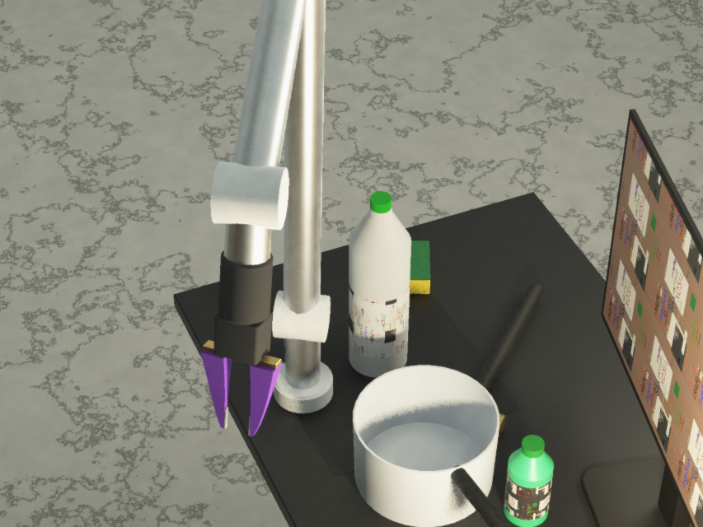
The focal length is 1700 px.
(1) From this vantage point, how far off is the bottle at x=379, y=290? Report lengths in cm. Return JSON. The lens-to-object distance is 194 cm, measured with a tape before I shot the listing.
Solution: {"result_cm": 194}
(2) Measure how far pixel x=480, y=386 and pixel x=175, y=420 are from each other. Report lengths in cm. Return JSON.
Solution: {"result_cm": 103}
